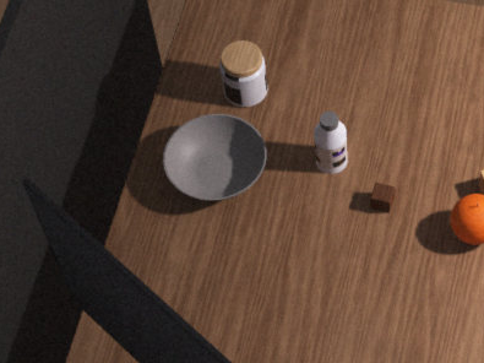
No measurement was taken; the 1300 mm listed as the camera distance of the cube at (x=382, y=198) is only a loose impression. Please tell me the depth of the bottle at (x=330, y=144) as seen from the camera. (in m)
about 2.2 metres
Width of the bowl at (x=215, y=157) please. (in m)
about 0.16 metres
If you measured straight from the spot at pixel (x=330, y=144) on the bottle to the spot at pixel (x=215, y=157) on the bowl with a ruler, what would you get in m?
about 0.21 metres
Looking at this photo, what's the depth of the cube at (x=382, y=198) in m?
about 2.21 metres
